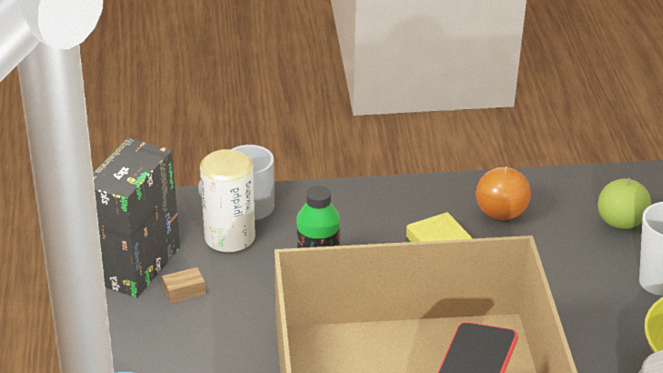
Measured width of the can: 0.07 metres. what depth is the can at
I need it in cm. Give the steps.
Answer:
Real span = 7.0 cm (as stated)
Edges: (202, 202), (253, 199)
Span in the image = sqrt((253 - 202)^2 + (202 - 199)^2) = 51 px
Focal length: about 1380 px
Depth = focal length * real span / span in the image = 1380 * 7.0 / 51 = 189.4 cm
